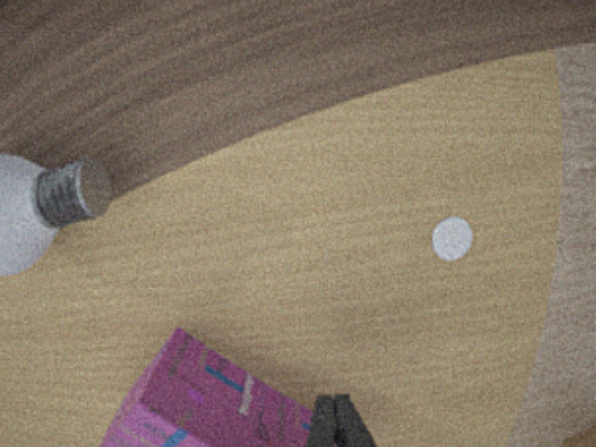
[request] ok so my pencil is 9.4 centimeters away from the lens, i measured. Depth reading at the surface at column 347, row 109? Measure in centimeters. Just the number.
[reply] 15
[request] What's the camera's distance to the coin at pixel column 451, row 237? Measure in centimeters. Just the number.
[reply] 16.4
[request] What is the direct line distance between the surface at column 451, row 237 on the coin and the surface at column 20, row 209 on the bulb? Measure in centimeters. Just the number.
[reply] 19.4
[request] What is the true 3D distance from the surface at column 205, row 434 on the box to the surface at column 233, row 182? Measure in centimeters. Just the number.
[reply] 11.1
